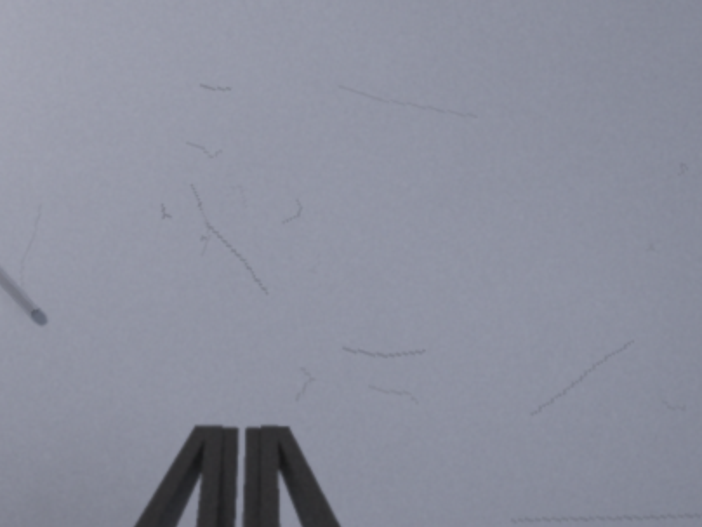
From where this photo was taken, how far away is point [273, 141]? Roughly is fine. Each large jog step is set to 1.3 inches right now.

9 inches.

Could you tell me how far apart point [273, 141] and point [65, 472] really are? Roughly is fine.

That's roughly 4 inches.

